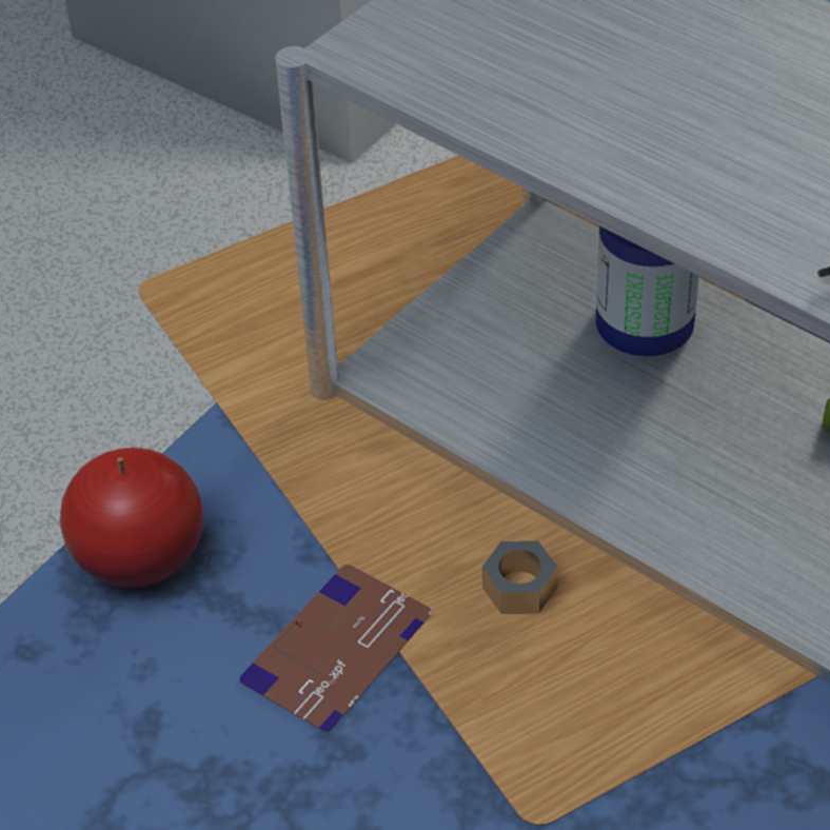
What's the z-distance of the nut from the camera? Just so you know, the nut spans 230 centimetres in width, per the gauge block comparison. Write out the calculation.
230 centimetres can't be right, so I'll go by the picture.
True span ≈ 3.6 cm
Opposite edges: (482, 577), (557, 577)
Apparent span = 557 − 482 = 75 px
Focal length ≈ 2040 px
Depth = focal length × true span ÷ apparent span = 2040 × 3.6 ÷ 75 = 97.9 cm
